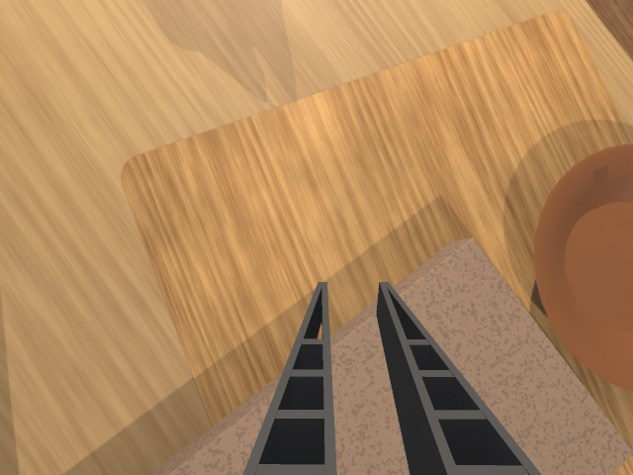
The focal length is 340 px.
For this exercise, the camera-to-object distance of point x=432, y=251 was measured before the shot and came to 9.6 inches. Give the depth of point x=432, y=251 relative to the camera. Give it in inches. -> The answer is 9.6 inches.
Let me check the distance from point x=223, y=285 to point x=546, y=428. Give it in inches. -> It comes to 8.8 inches.
